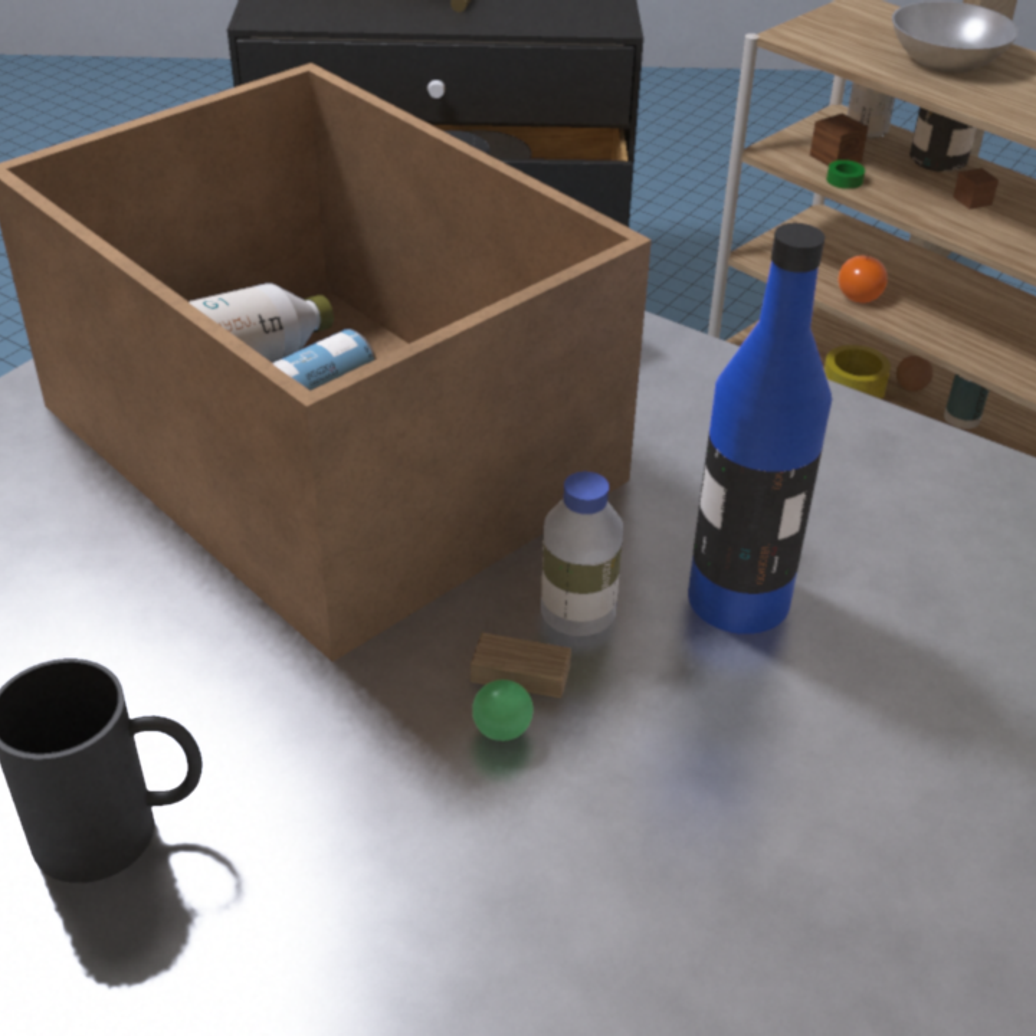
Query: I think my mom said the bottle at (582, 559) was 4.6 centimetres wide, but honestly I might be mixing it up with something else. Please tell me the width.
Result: 5.3 centimetres.
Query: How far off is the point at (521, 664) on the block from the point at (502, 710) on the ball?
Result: 5.8 centimetres.
